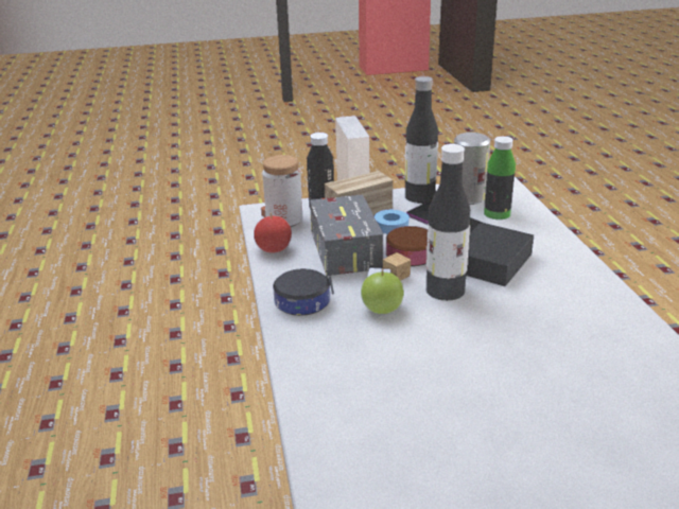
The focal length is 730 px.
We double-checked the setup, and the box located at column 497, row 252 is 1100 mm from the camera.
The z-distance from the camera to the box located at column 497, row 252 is 1100 mm.
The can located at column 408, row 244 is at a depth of 1136 mm.
